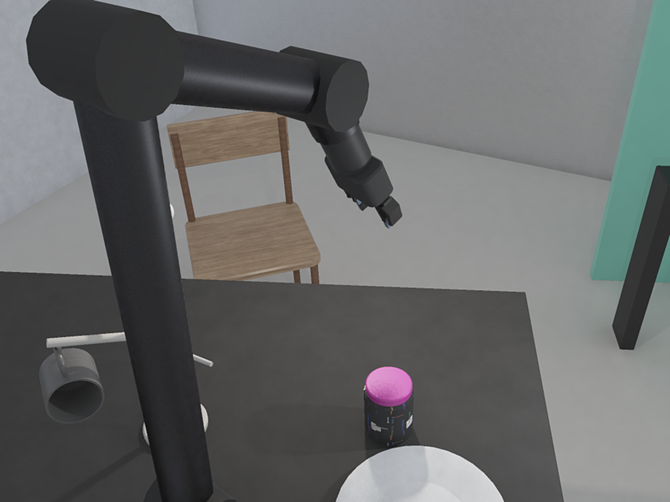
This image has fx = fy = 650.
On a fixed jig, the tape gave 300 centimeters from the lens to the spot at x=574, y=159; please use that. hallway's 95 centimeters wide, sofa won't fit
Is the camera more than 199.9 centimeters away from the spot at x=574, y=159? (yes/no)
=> Yes
